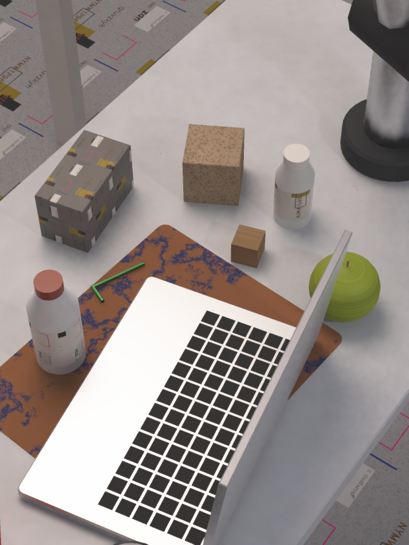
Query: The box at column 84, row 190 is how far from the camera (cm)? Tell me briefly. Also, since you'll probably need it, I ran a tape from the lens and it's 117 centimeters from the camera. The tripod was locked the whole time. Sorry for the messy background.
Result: The depth is 117 centimeters.
